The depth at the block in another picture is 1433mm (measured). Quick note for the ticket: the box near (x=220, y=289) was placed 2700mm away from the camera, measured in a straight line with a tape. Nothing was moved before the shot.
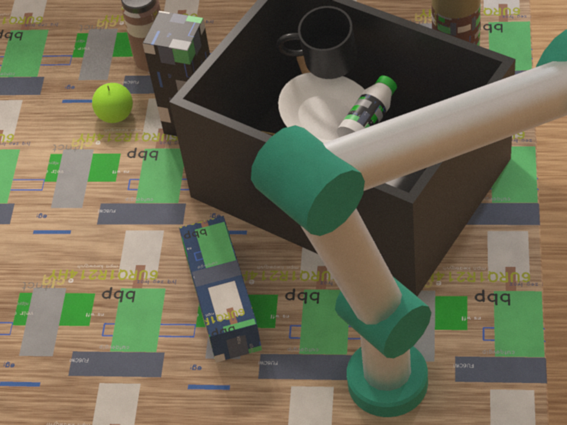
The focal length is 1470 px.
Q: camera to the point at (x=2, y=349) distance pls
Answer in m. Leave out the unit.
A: 2.77
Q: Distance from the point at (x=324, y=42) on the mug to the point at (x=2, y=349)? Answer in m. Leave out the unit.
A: 0.86
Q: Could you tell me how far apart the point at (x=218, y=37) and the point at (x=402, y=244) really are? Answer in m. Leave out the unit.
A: 0.82
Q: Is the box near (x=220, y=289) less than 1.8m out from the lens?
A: No.
